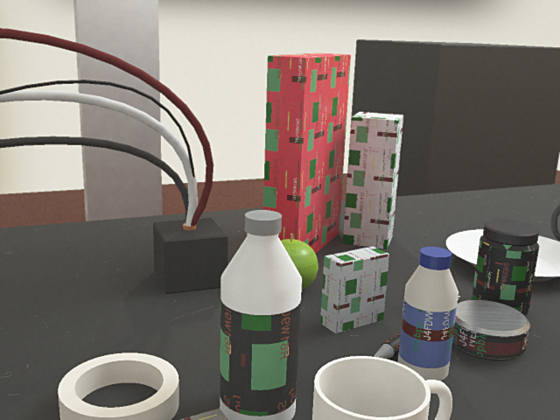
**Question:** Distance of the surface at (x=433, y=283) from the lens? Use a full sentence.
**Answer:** Seen from the camera, the surface at (x=433, y=283) lies at a depth of 23 inches.

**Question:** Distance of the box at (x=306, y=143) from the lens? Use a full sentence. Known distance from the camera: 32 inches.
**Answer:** The camera depth at the box at (x=306, y=143) is 32 inches.

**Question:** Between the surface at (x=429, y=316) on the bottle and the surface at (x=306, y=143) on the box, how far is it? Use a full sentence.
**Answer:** The surface at (x=306, y=143) on the box and the surface at (x=429, y=316) on the bottle are 12.8 inches apart.

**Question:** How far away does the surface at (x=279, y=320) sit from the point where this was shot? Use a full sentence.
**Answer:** The distance between the lens and the surface at (x=279, y=320) is 18.9 inches.

